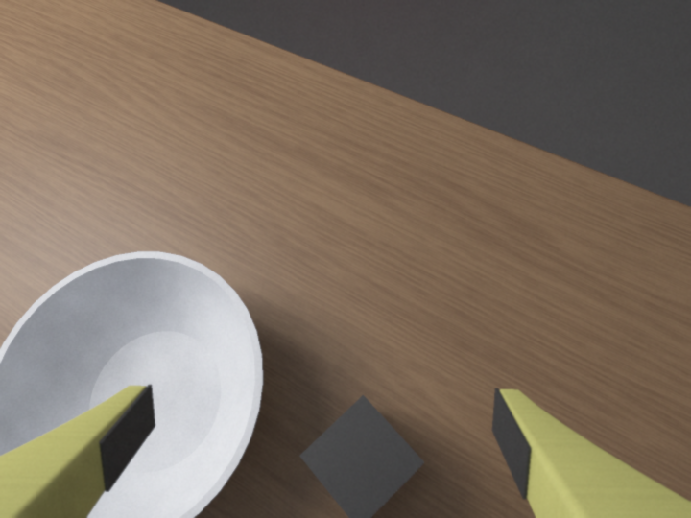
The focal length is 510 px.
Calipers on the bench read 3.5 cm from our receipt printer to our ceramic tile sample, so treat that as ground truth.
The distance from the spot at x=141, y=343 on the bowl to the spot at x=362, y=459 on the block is 12.2 cm.
